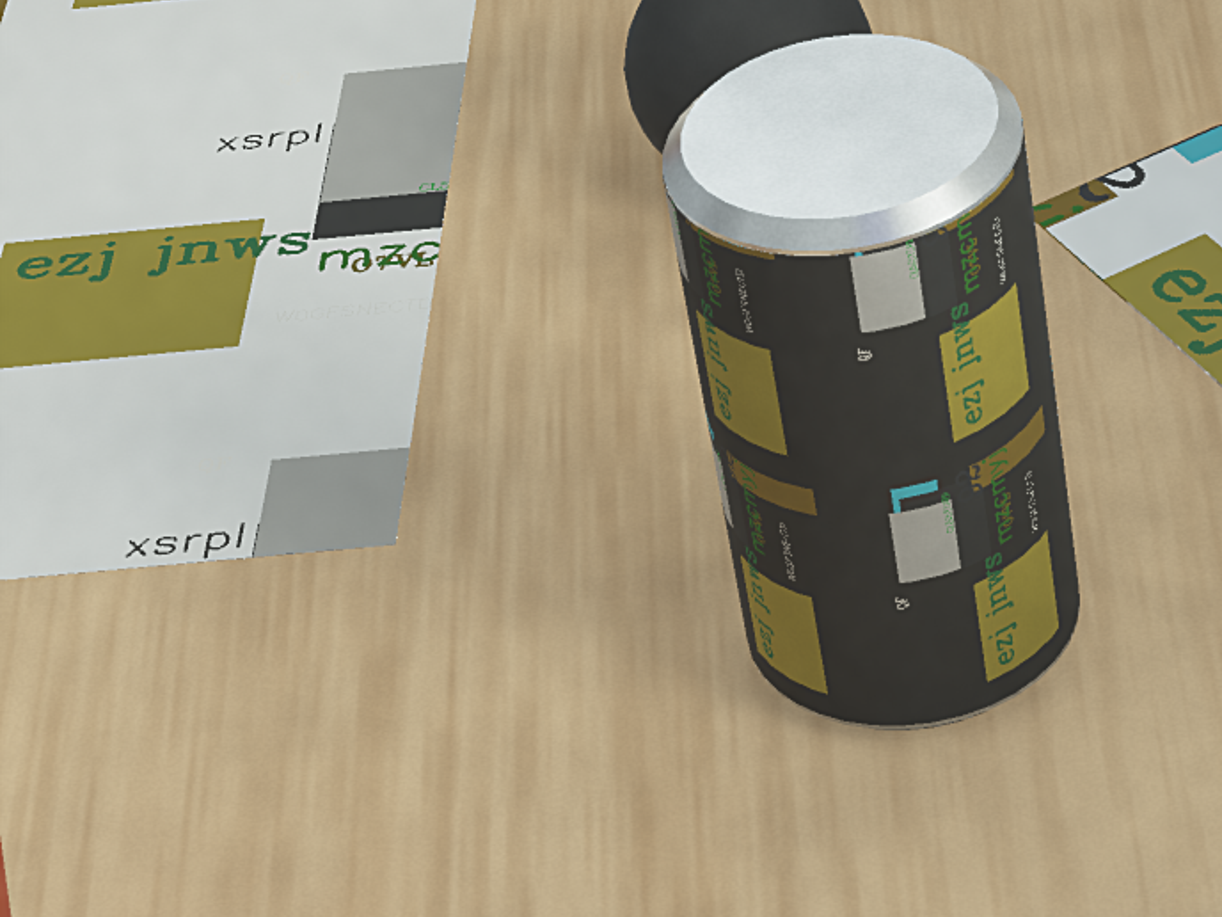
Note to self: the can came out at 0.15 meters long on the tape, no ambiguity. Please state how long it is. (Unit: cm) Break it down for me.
Physical span = 15.0 cm, as given
Answer: 15.0 cm
